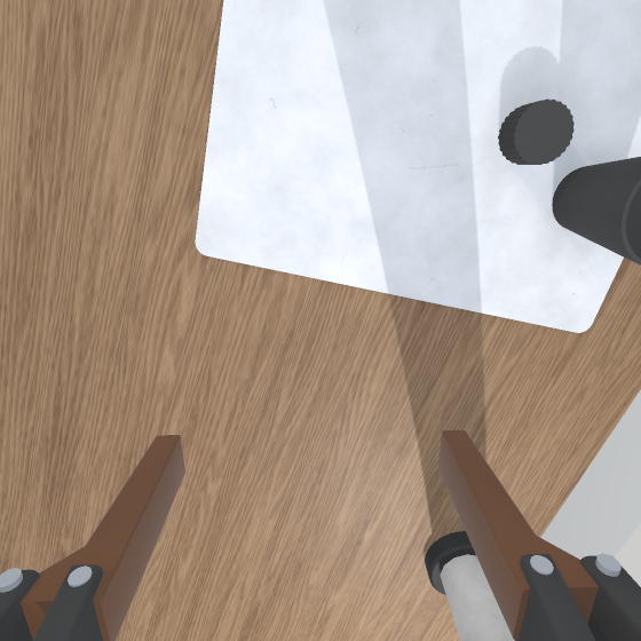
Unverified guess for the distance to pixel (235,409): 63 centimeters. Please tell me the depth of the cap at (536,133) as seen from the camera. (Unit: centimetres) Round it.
About 34 centimeters.

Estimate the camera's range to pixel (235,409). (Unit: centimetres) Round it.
About 45 centimeters.

